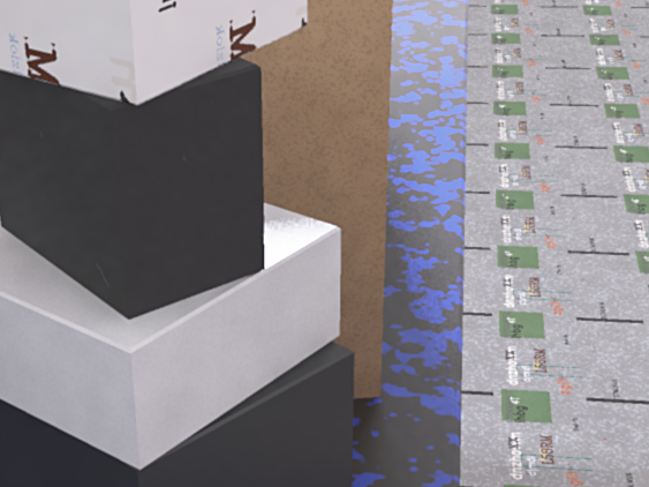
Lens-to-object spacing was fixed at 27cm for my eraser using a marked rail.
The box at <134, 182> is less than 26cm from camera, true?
No.
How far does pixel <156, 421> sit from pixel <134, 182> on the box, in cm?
Around 6cm.
